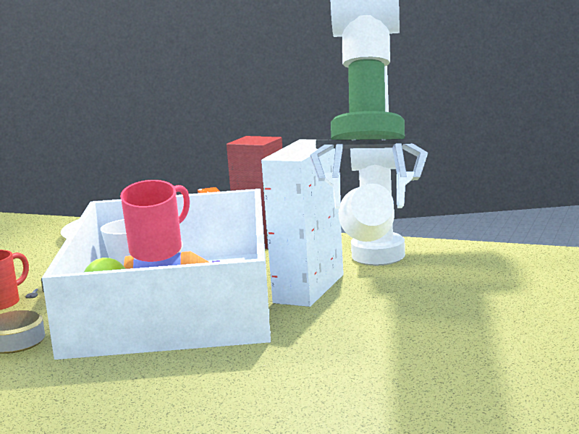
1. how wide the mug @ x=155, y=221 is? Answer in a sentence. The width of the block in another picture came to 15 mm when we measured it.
I'd estimate 91 mm.
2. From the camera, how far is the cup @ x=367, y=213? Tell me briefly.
Estimated at 981 mm.
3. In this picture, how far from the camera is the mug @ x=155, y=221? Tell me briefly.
1351 mm from the camera.
